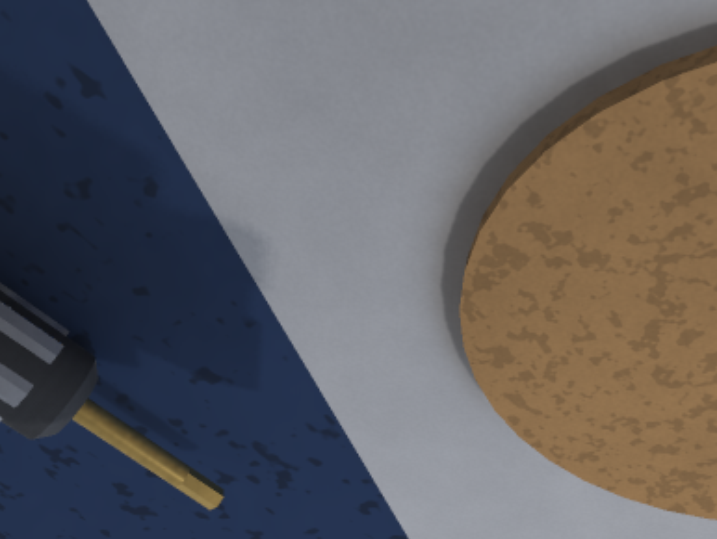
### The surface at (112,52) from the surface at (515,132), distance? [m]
roughly 0.059 m

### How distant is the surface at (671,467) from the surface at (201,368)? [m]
roughly 0.092 m

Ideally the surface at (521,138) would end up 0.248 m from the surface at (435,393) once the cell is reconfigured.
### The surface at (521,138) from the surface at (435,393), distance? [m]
roughly 0.058 m

